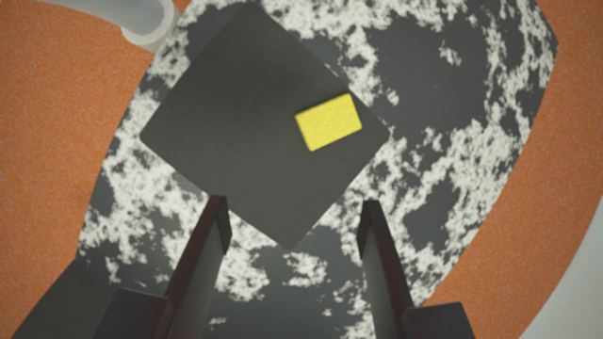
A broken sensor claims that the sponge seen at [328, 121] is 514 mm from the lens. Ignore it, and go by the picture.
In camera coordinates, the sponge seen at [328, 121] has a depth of 407 mm.
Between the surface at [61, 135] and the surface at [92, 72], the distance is 358 mm.
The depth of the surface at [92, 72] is 952 mm.
